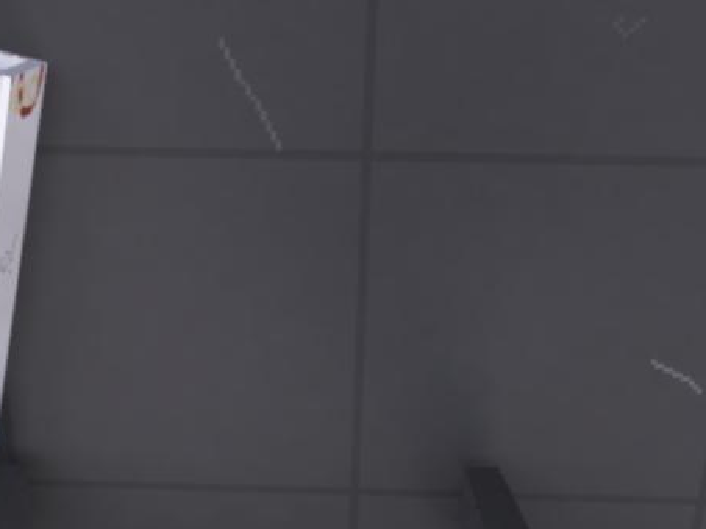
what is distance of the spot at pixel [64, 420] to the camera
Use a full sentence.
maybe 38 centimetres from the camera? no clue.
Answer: In camera coordinates, the spot at pixel [64, 420] has a depth of 12.8 centimetres.
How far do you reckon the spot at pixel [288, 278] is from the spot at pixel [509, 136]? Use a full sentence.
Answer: As the crow flies, the spot at pixel [288, 278] to the spot at pixel [509, 136] is 3.6 centimetres.
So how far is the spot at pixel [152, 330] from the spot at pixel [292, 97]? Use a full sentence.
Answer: The 3D distance between the spot at pixel [152, 330] and the spot at pixel [292, 97] comes to 4 centimetres.
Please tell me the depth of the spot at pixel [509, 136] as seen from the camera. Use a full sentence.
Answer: The distance between the lens and the spot at pixel [509, 136] is 11.4 centimetres.
